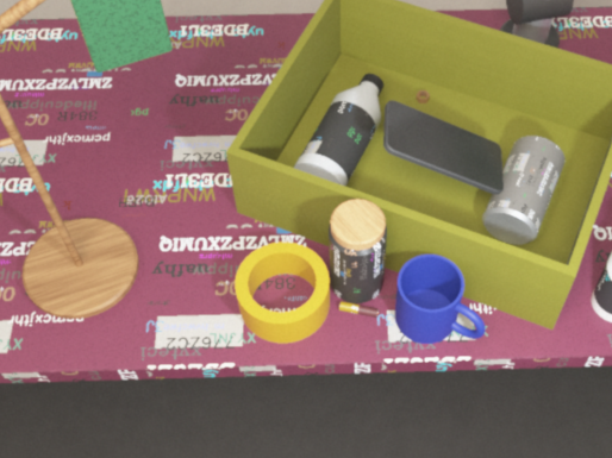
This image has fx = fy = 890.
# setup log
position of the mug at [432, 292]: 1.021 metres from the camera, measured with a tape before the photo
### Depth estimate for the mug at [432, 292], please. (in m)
1.021 metres

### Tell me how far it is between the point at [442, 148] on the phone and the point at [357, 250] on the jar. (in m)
0.173 metres

